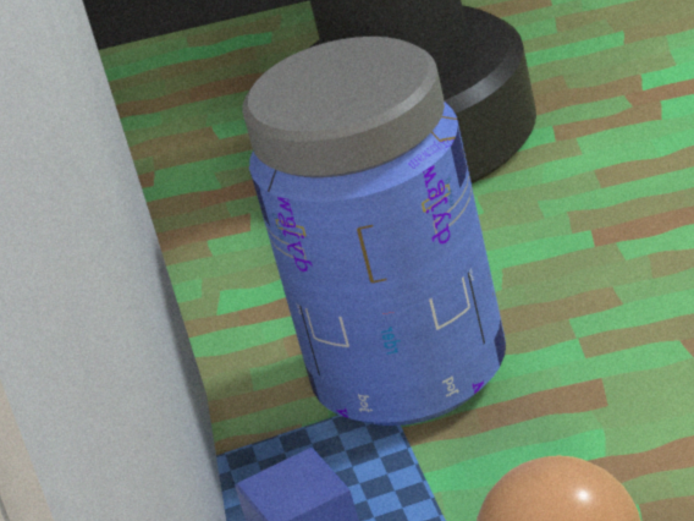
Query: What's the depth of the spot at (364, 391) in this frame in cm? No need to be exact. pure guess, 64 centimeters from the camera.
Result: 63
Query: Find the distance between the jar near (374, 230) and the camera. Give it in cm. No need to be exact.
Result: 60
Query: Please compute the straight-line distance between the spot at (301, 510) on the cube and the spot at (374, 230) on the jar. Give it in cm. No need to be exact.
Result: 8
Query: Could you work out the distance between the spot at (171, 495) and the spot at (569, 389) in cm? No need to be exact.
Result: 19
